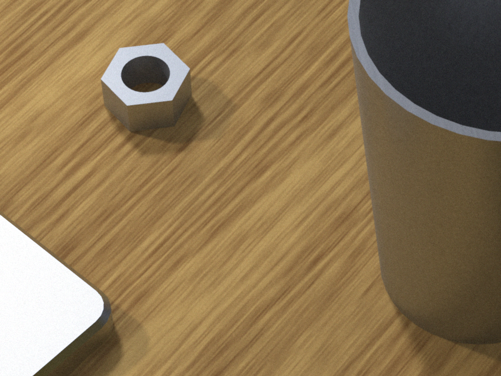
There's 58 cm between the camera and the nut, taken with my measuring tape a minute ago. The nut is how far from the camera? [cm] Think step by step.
Distance from the camera = 58.0 cm (as stated)
So the depth is 58.0 cm.
